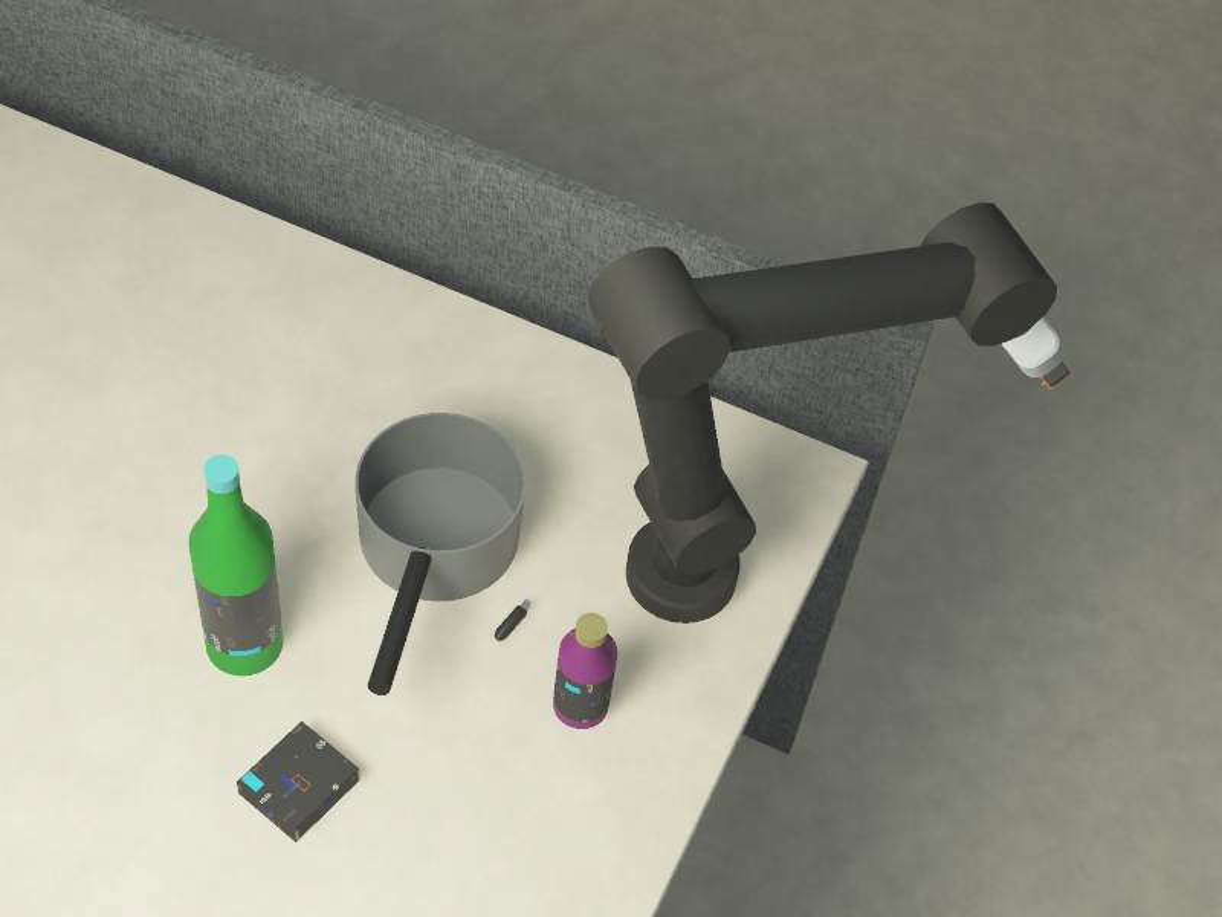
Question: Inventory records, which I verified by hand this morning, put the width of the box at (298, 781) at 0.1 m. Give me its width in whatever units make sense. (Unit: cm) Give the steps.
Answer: True size = 10.0 cm, as given
So the width is 10.0 cm.
